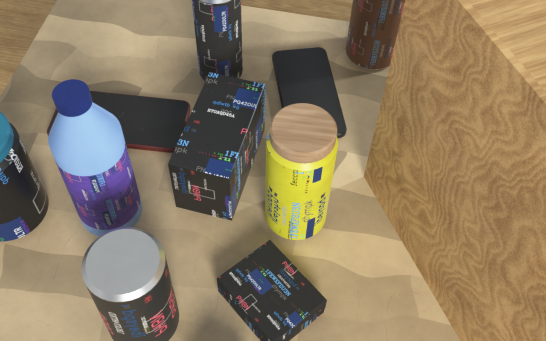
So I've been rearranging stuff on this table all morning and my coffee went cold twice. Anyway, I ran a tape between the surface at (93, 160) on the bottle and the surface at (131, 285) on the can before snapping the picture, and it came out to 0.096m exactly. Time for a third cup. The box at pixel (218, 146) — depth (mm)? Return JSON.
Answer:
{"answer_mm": 498}
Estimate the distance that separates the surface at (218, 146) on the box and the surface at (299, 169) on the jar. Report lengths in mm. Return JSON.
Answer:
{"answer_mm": 85}
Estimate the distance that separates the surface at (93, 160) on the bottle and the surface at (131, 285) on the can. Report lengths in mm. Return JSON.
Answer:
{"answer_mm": 96}
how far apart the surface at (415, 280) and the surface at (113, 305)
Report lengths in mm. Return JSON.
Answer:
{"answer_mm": 234}
